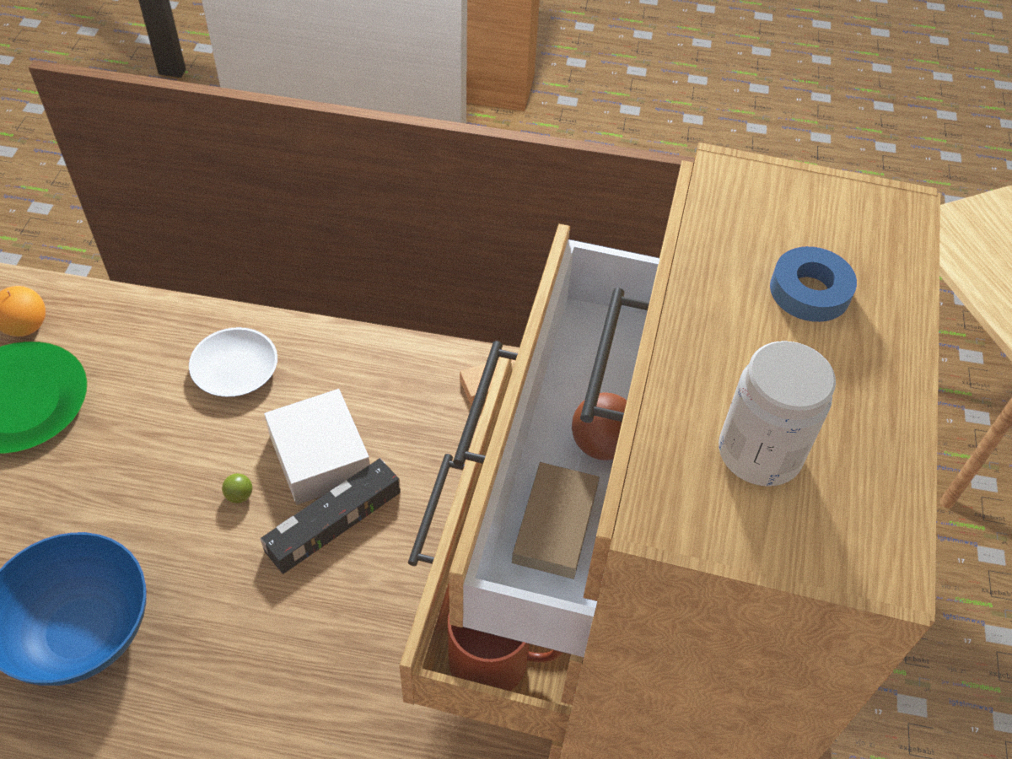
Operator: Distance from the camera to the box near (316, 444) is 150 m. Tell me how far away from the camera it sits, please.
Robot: I think there's been a mix-up: it looks like 1.444 m, not 150 m.
